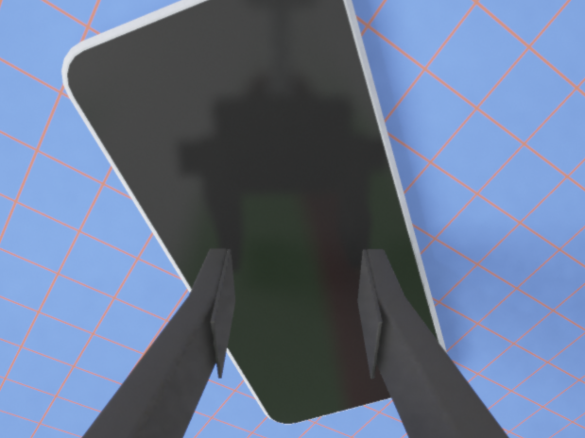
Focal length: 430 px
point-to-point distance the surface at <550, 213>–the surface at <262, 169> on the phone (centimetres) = 9.7
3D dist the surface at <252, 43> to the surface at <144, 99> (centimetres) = 3.2
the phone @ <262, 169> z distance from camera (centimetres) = 12.2
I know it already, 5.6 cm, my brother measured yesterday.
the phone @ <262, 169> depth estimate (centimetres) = 5.6
